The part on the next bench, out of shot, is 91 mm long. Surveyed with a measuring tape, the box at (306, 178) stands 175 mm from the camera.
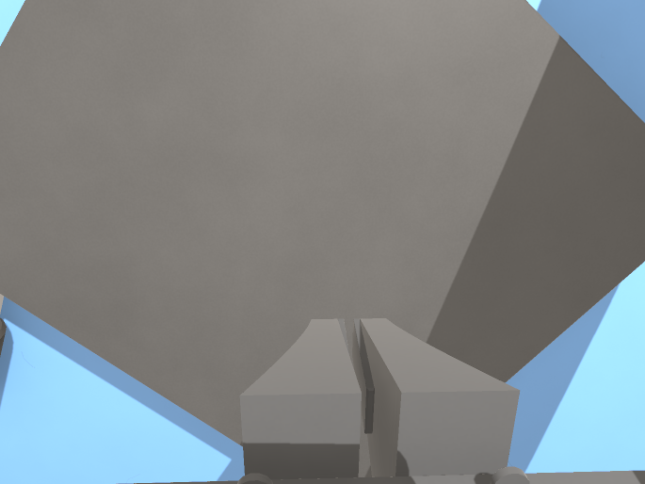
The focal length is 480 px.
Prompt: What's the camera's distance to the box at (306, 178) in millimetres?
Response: 175 mm.

